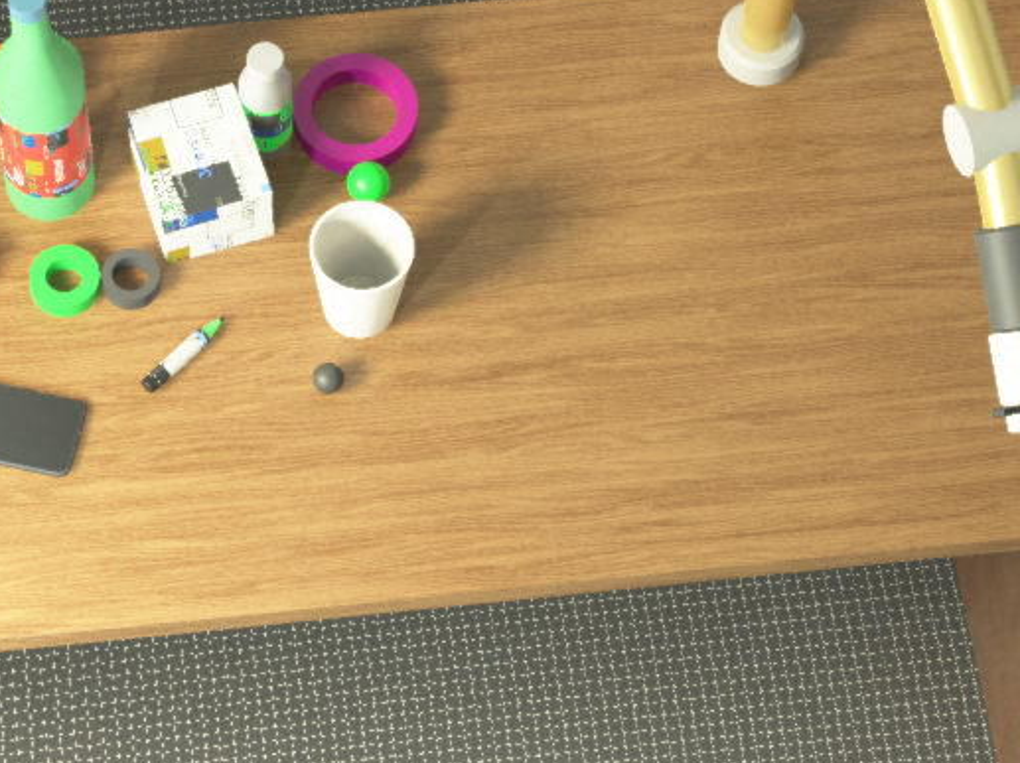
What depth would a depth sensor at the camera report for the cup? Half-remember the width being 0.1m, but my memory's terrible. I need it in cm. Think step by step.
Actual span ≈ 7.7 cm
Edges: (314, 269), (407, 269)
Span in the image = 407 - 314 = 93 px
Focal length ≈ 3540 px
Distance = focal length · actual span / span in the image = 3540 · 7.7 / 93 = 293.1 cm
